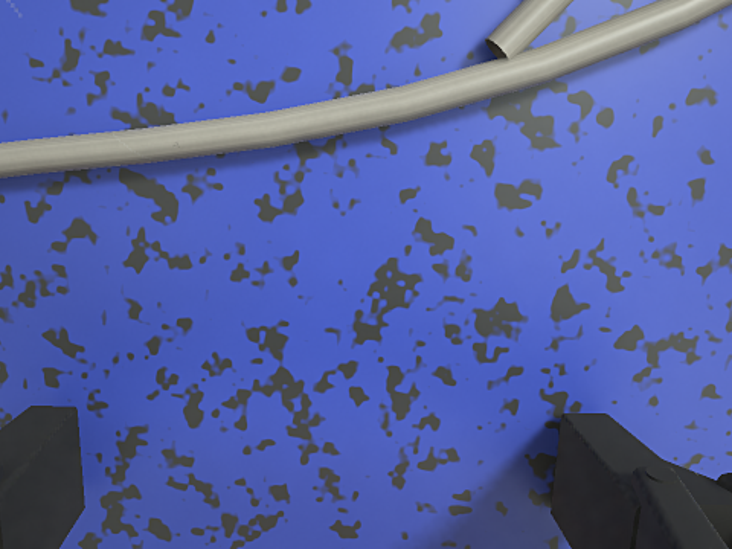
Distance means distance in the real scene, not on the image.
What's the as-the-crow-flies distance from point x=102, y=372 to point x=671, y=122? 122 millimetres.
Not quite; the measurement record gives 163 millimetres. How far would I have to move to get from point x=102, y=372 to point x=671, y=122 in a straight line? 163 millimetres.
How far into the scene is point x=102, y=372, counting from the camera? 172 millimetres.
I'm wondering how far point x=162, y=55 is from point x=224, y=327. 71 millimetres.
